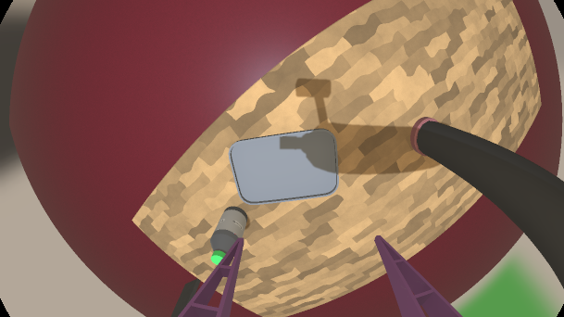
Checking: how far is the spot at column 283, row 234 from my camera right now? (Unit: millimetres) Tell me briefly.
About 471 millimeters from the camera.
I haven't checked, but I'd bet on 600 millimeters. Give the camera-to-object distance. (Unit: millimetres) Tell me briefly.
About 471 millimeters from the camera.
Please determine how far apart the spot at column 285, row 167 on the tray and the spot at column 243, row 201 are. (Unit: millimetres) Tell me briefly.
About 133 millimeters, straight-line.
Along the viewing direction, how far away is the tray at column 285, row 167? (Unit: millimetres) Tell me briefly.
The tray at column 285, row 167 sits about 407 millimeters away.
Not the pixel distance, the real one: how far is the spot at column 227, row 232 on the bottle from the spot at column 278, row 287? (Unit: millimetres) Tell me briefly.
Just about 358 millimeters.
